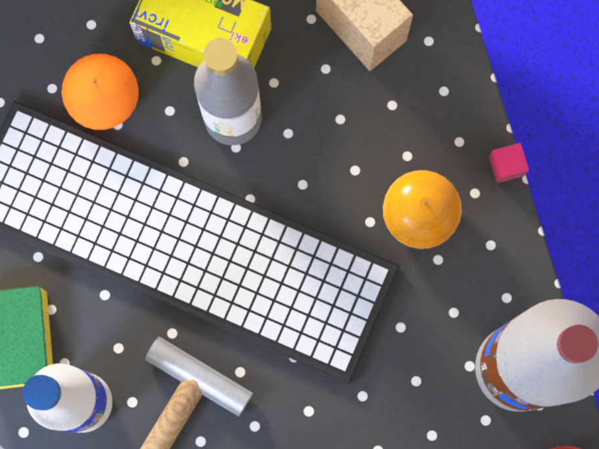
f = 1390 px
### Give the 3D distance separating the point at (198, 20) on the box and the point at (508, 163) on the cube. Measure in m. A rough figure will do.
0.3 m.

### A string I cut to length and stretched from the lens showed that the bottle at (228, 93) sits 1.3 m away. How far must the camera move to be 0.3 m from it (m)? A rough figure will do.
1 m.

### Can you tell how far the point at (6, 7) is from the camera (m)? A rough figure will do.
1.5 m.

